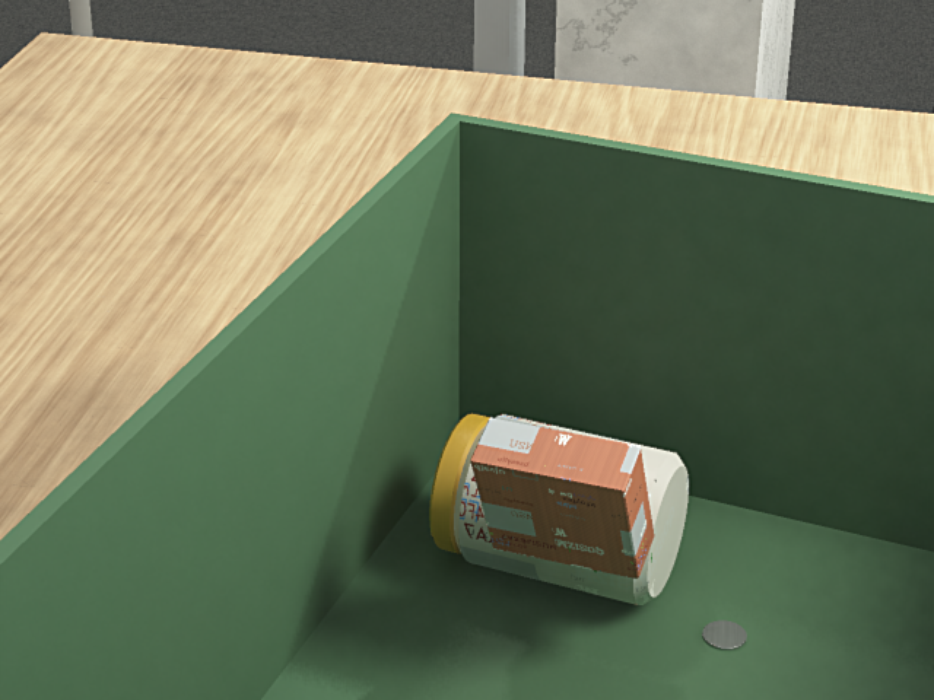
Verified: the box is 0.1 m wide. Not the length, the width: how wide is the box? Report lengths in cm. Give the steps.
Actual span = 10.0 cm (your figure)
So the width is 10.0 cm.
